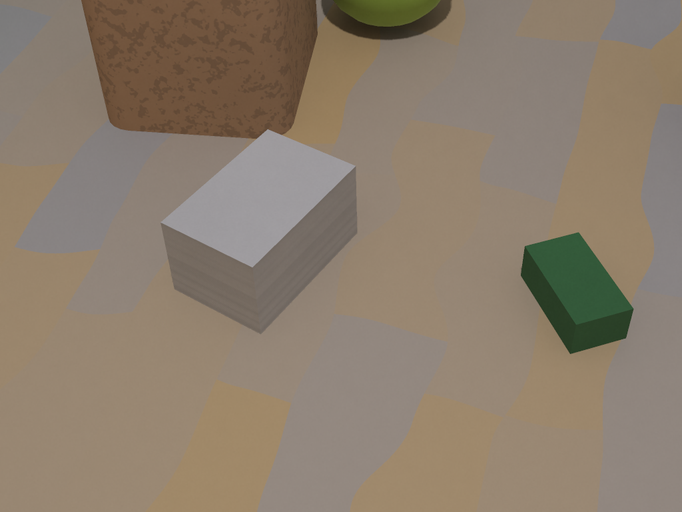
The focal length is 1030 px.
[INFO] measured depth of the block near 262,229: 339 mm.
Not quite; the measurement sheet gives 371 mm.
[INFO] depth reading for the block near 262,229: 371 mm.
